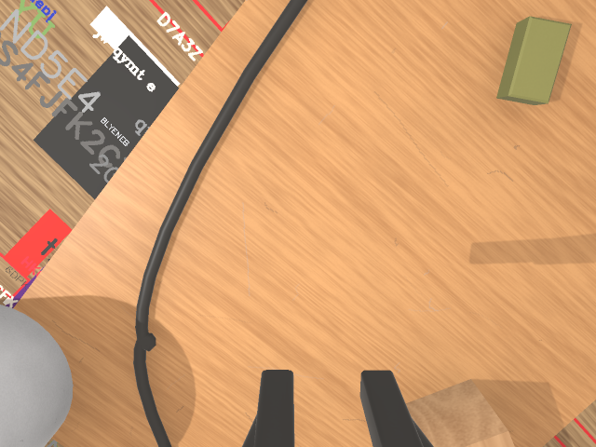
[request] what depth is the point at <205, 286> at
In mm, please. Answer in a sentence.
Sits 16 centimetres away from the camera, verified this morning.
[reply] It's 160 millimeters.
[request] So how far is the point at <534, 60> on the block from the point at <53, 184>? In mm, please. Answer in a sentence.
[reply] I get 168 millimeters.
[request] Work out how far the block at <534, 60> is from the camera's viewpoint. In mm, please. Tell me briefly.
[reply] Depth: 136 millimeters.
